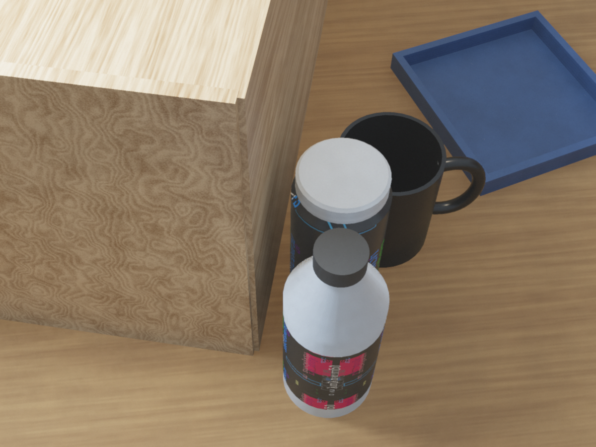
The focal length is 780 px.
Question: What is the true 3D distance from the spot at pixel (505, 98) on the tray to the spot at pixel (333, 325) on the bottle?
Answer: 358mm

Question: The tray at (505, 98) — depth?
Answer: 697mm

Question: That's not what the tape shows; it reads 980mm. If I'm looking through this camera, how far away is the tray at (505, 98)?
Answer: 980mm

